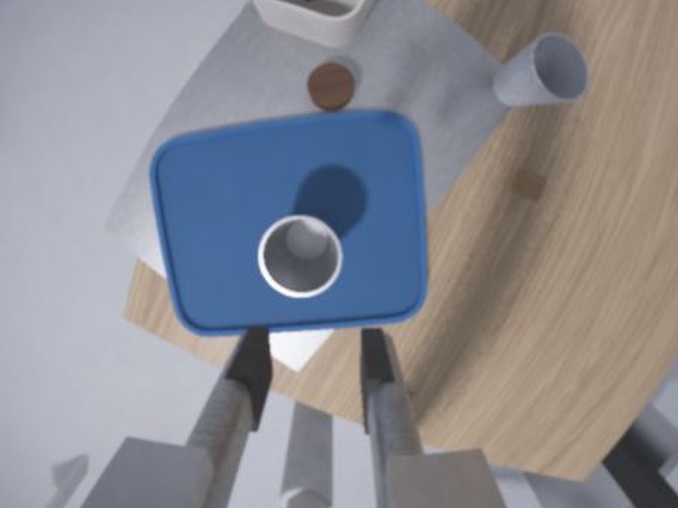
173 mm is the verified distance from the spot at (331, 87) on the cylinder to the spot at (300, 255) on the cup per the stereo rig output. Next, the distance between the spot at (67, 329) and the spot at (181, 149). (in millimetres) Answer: 1527 mm
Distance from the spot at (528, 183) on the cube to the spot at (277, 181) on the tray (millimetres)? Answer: 262 mm
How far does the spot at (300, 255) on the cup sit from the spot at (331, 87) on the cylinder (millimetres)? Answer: 173 mm
